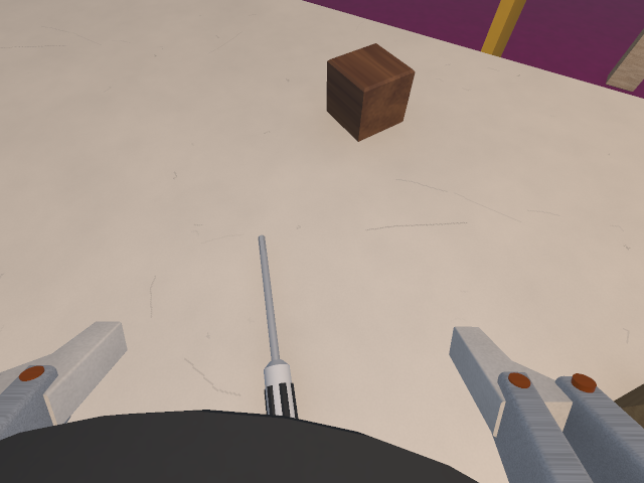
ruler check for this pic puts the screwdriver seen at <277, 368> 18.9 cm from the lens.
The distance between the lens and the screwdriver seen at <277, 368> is 18.9 cm.
